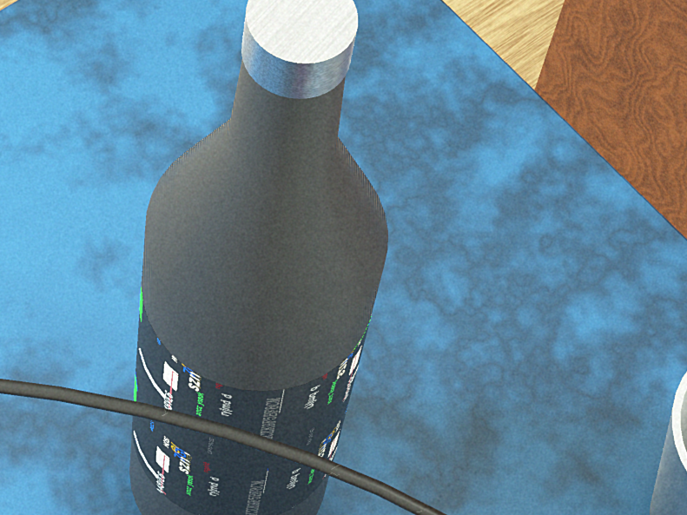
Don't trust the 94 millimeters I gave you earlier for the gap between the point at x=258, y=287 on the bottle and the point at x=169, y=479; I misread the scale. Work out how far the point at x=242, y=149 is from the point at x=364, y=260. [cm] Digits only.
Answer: 6.5
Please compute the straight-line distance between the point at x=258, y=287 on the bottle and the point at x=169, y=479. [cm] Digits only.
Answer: 14.8
